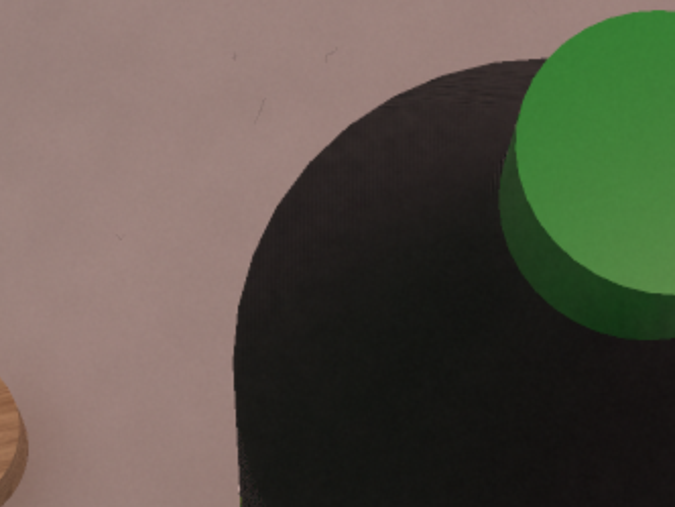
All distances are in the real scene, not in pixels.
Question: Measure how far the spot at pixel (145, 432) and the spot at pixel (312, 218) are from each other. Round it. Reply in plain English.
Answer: 25 cm or so.

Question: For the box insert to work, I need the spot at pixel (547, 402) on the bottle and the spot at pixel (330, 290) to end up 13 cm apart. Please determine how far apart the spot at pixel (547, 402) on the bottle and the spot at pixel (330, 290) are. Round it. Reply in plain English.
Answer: Around 4 cm, point to point.

